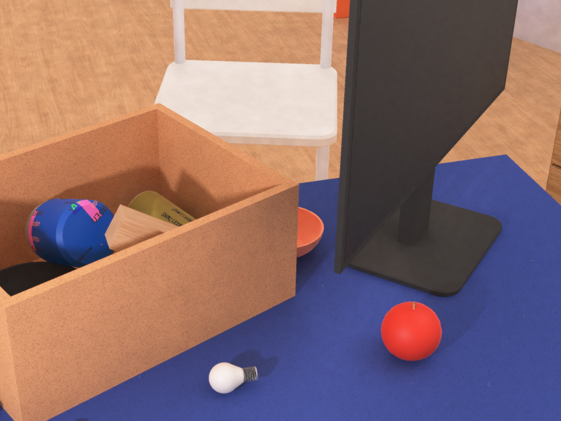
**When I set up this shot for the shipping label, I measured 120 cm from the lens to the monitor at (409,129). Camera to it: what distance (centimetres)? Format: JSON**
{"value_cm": 120}

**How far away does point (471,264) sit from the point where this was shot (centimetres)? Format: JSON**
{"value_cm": 135.4}

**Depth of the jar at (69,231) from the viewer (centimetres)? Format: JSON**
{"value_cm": 119.2}

